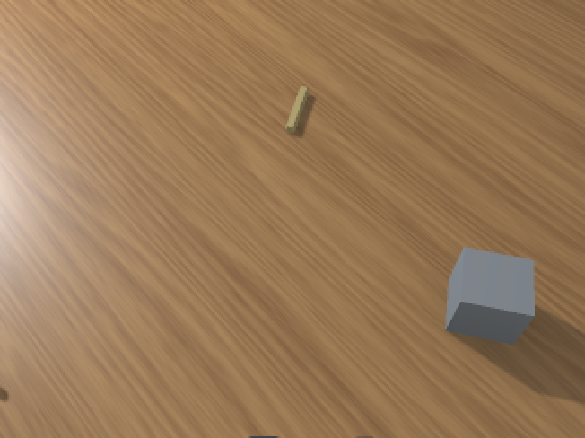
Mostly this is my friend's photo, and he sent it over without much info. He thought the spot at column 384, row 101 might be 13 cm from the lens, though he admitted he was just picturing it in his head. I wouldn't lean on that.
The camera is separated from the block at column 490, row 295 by 29.7 cm.
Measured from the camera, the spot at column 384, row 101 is 40.6 cm away.
